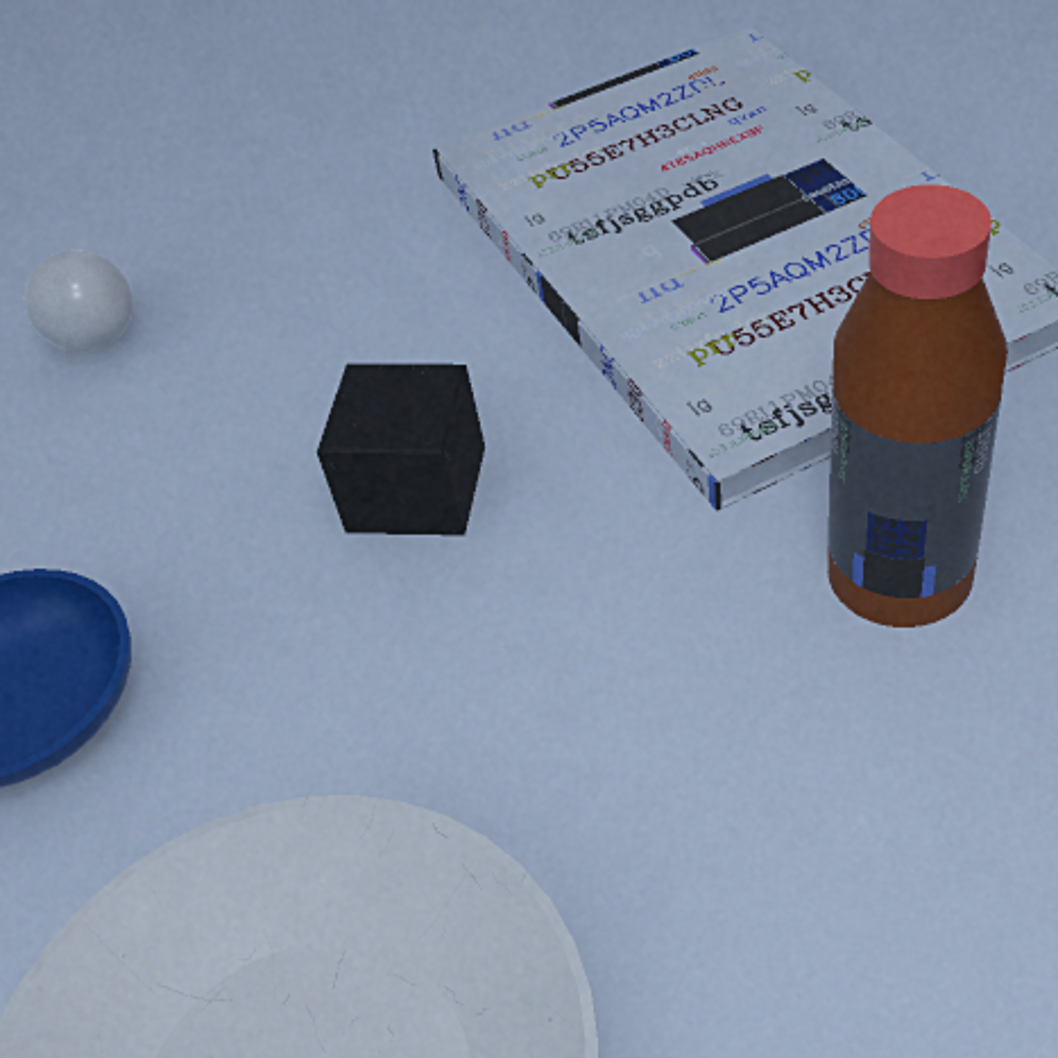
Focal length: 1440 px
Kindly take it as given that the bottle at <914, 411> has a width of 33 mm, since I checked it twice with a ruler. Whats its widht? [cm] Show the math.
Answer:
Real span = 3.3 cm, as given
There's nothing to calculate: the width is 3.3 cm.
